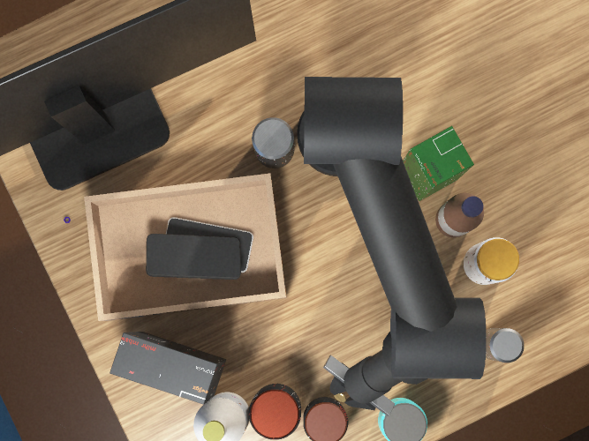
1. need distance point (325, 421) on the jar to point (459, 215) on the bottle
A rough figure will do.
Roughly 0.4 m in a straight line.
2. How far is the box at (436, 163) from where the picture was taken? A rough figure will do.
Its depth is about 1.8 m.
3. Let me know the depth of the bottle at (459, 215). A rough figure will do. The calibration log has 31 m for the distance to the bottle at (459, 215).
I think there's been a mix-up: it looks like 1.8 m, not 31 m.
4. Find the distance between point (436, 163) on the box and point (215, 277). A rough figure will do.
They're about 0.4 m apart.
